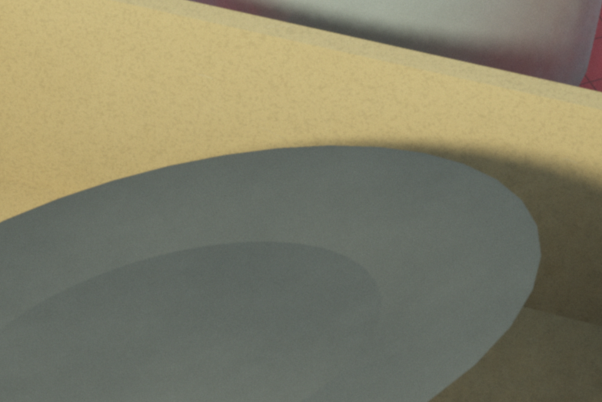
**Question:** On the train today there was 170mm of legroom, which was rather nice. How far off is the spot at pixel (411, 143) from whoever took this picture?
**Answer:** About 740mm from the camera.

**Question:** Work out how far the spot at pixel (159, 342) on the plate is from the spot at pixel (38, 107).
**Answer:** approx 205mm

